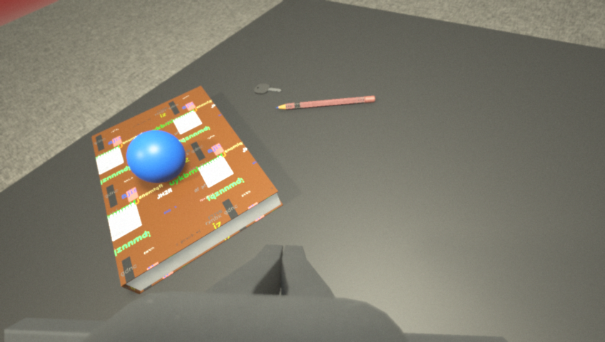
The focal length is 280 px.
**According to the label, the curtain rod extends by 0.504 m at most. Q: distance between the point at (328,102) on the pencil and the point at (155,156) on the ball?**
0.231 m

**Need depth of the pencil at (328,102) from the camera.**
0.393 m

